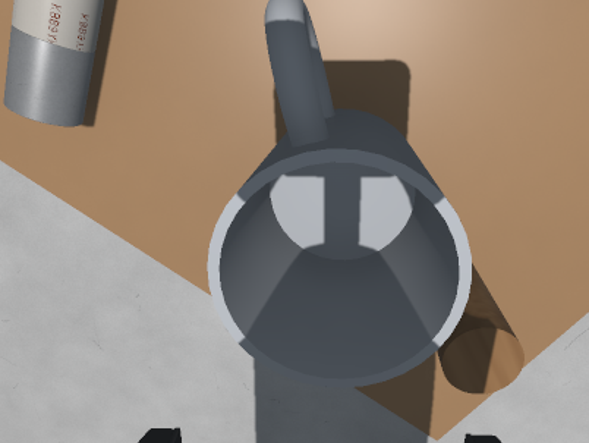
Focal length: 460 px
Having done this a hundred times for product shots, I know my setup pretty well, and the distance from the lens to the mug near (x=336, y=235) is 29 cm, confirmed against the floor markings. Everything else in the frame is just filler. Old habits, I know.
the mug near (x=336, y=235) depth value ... 29 cm
